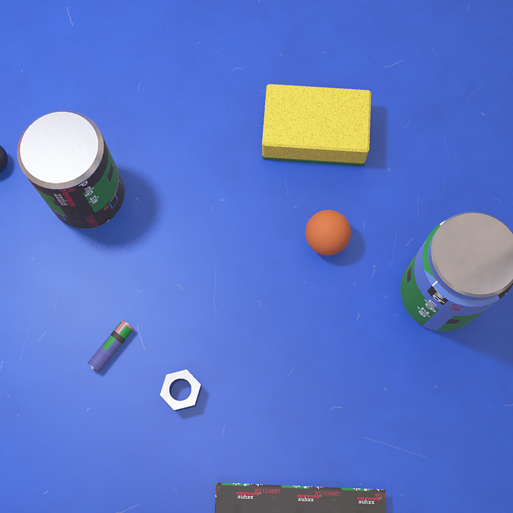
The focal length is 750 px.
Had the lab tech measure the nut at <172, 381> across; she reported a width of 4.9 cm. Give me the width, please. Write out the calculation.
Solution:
Actual span = 4.9 cm, as given
No estimate is needed, so the answer is 4.9 cm.
